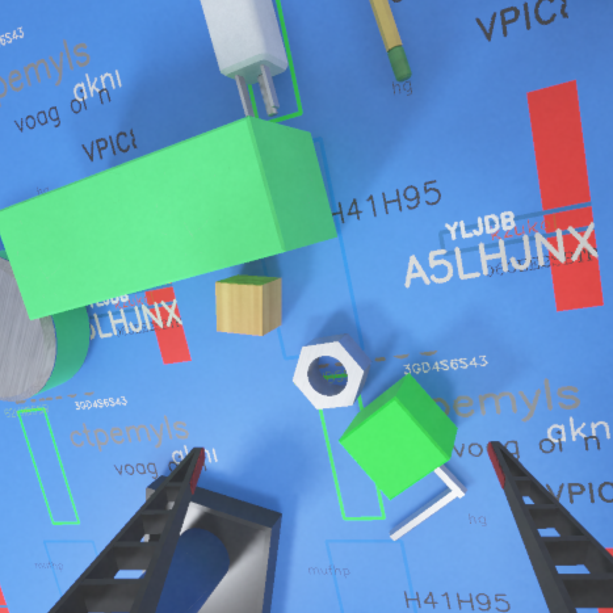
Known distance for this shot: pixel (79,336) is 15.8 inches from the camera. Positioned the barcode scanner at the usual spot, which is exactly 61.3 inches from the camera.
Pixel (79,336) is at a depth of 15.8 inches.
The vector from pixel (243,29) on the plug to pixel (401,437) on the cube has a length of 9.1 inches.
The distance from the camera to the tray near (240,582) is 16.2 inches.
